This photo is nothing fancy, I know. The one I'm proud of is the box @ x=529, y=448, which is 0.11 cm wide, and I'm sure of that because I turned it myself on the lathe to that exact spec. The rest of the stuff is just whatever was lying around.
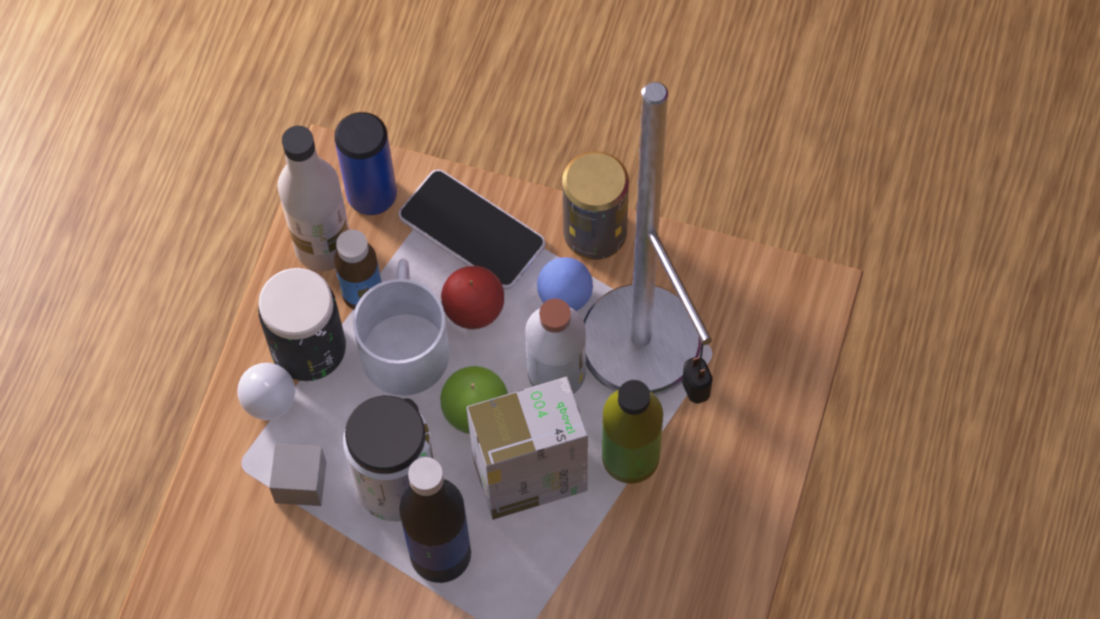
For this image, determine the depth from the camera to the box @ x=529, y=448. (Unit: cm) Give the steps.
0.11 cm can't be right, so I'll go by the picture.
Actual size ≈ 11.1 cm
Opposite edges: (475, 464), (585, 430)
Size in pixels = √((585 - 475)² + (464 - 430)²) = 115 px
Focal length ≈ 2270 px
Distance from the camera = focal length × actual size / size in pixels = 2270 × 11.1 / 115 = 219.1 cm
